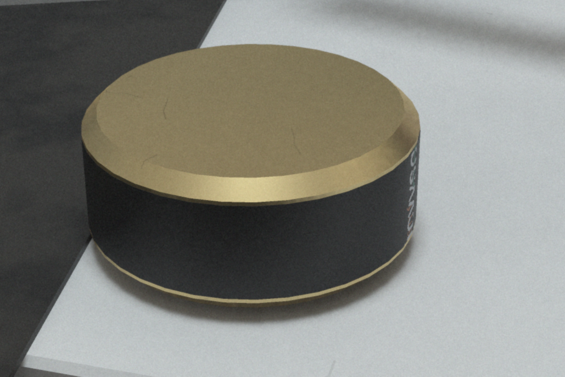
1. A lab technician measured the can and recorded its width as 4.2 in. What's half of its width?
2.1 in
